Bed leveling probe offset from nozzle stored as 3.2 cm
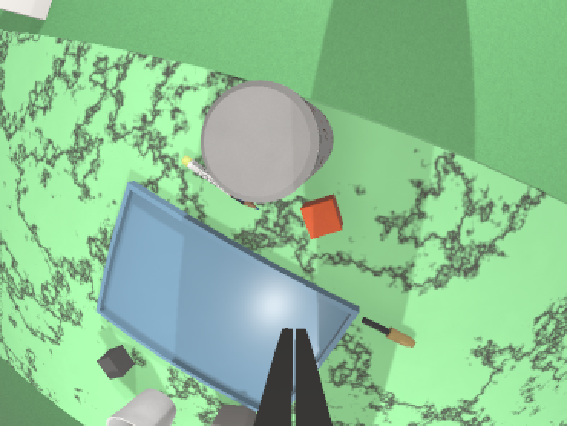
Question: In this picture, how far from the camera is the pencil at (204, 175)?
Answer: 30.5 cm.

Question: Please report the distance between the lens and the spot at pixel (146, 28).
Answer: 91.1 cm.

